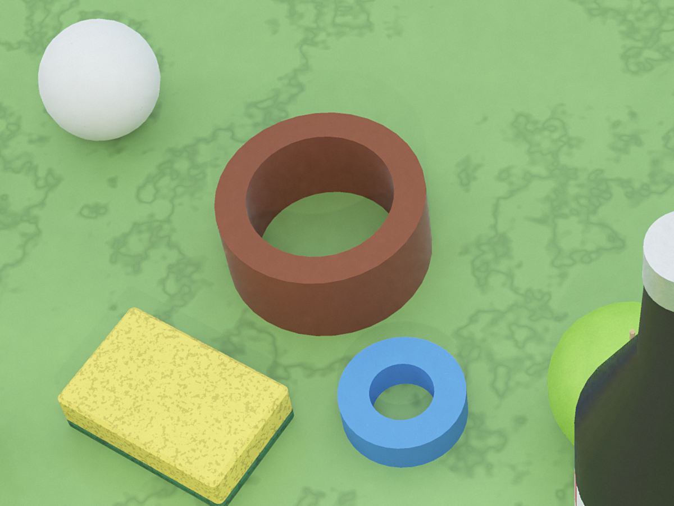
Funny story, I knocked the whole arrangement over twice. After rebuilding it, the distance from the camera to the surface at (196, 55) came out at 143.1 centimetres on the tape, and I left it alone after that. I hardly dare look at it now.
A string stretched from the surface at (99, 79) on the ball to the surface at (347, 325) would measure 25 centimetres.
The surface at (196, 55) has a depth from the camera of 143.1 centimetres.
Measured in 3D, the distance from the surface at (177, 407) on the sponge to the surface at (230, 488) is 6.2 centimetres.
